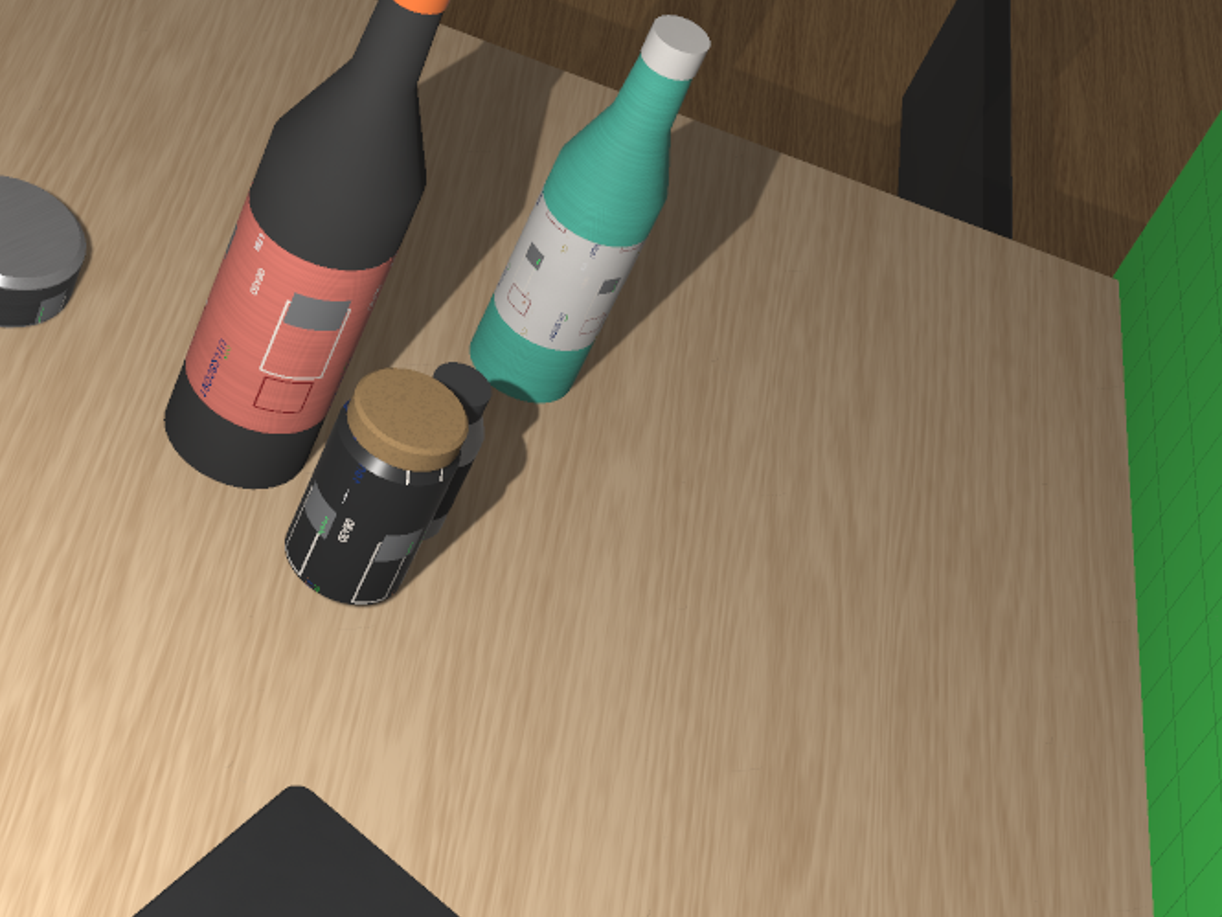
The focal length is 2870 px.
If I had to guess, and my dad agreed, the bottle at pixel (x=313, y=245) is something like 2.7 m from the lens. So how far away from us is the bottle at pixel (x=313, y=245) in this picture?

1.32 m

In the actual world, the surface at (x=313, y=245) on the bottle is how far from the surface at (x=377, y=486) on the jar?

0.12 m

